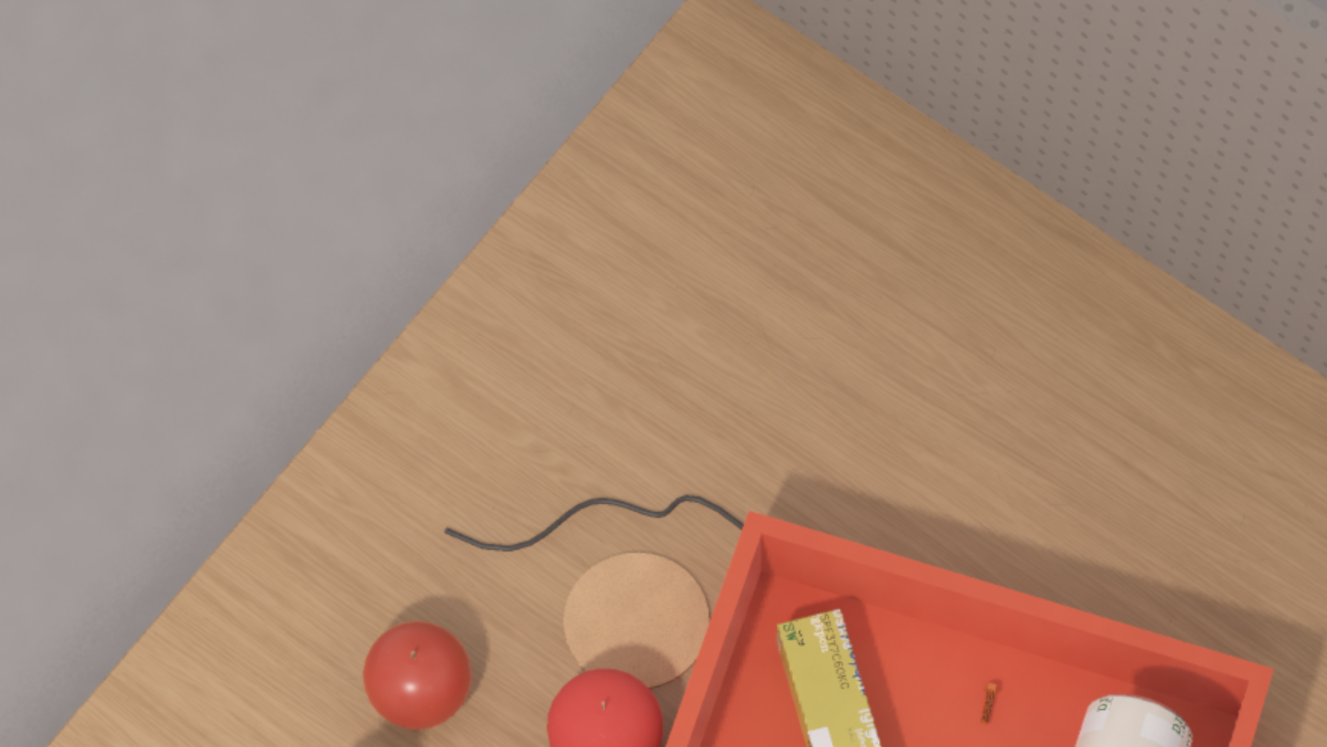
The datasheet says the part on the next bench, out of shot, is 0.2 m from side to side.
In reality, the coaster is 0.1 m wide.
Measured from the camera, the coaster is 3.02 m away.
